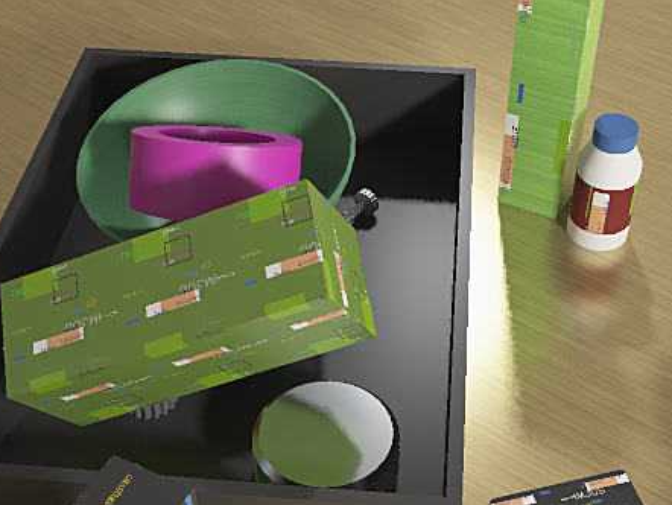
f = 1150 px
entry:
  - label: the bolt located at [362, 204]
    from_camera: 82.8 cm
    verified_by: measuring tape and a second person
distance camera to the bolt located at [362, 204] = 82.8 cm
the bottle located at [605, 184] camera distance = 77.2 cm
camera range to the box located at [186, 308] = 61 cm
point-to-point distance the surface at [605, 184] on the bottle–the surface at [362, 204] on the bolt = 17.2 cm
